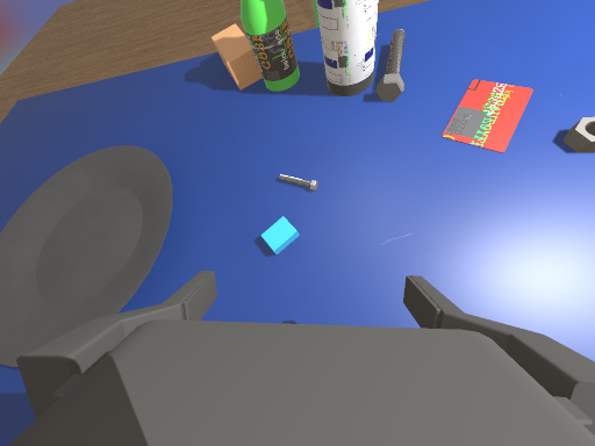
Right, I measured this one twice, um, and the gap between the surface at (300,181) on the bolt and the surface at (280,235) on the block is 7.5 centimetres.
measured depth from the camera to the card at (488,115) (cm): 27.3
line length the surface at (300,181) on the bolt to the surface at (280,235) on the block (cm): 7.5
